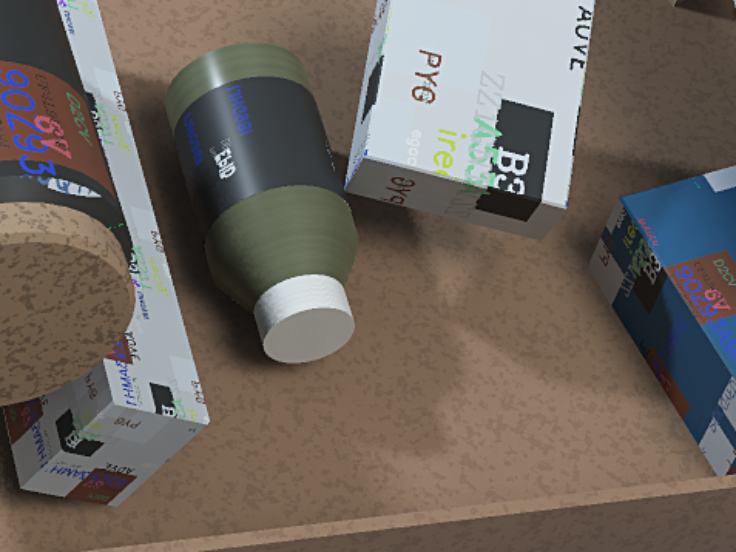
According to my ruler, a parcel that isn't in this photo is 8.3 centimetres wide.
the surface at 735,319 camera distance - 90.5 centimetres
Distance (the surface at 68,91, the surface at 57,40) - 2.4 centimetres
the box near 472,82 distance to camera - 90.3 centimetres
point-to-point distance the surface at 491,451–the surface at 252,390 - 8 centimetres
